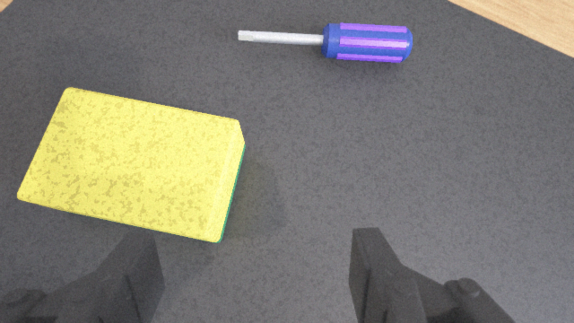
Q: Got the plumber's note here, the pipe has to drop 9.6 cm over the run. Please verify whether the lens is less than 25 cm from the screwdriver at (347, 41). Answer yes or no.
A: yes
